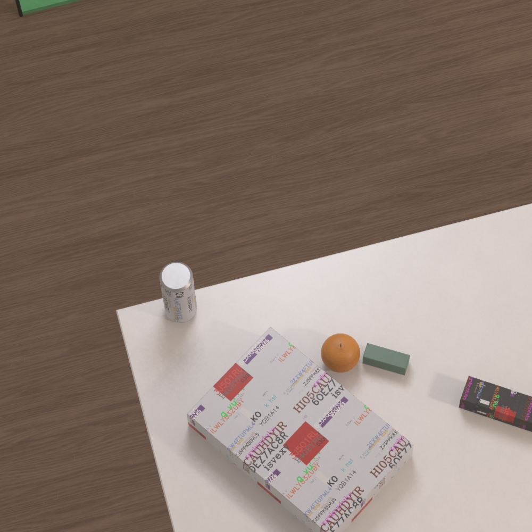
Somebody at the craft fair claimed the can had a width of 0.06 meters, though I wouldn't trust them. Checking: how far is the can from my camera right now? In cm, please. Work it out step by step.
Actual size: about 5.1 cm
Opposite edges: (162, 294), (194, 289)
Size in the image = sqrt((194 - 162)^2 + (294 - 289)^2) = 32 px
Focal length: about 2020 px
Distance from the camera = focal length * actual size / size in the image = 2020 * 5.1 / 32 = 321.9 cm
